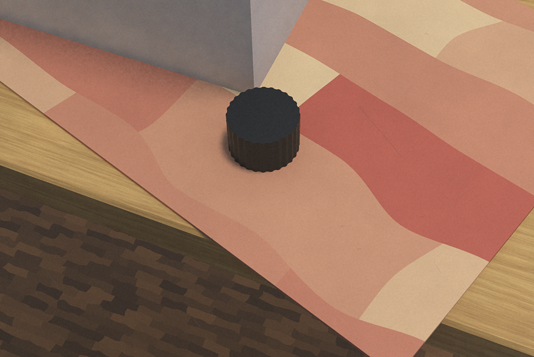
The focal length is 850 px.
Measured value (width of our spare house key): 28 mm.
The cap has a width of 35 mm.
